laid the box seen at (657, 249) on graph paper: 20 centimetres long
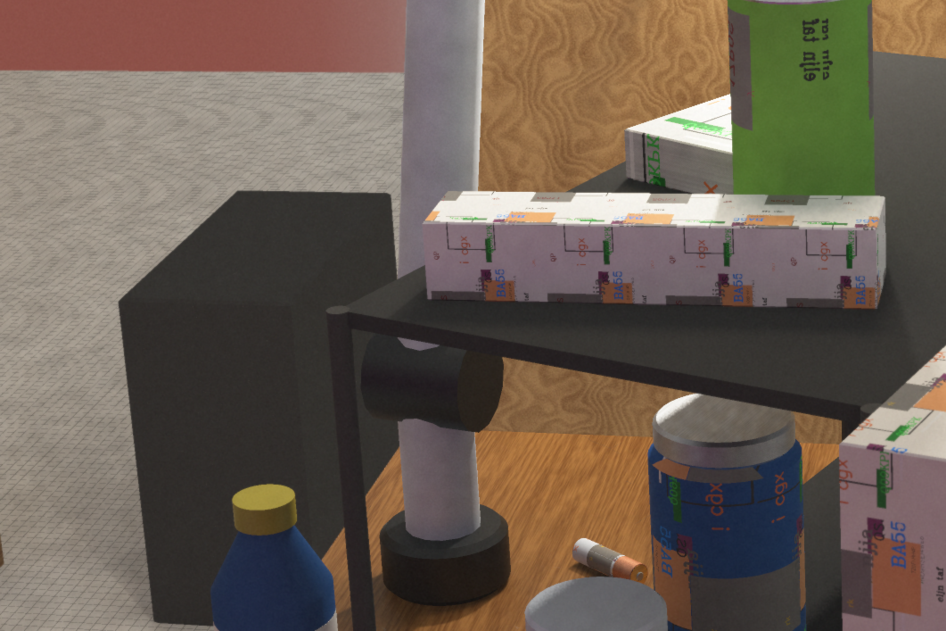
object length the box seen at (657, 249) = 20 centimetres.
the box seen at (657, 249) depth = 111.7 centimetres.
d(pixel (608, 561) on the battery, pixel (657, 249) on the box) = 38.5 centimetres.
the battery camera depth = 145.9 centimetres.
